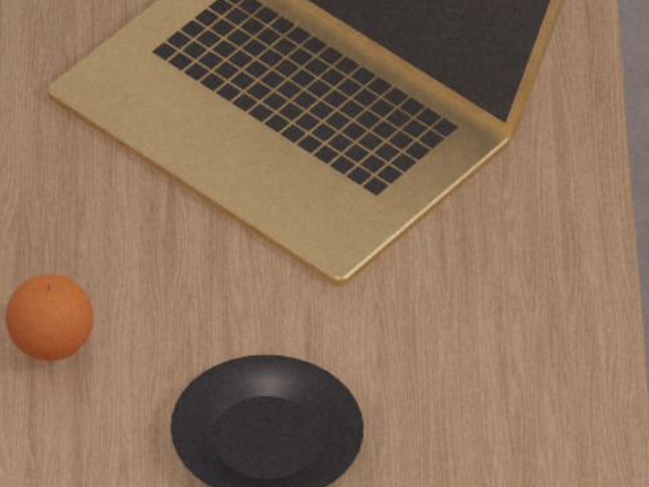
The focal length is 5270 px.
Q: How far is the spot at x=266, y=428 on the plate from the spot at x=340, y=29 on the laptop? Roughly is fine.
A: Roughly 47 centimeters.
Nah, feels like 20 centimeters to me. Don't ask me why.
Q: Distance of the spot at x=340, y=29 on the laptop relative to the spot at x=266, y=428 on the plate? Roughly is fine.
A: Roughly 47 centimeters.
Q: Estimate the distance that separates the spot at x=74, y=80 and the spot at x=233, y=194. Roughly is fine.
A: Roughly 20 centimeters.
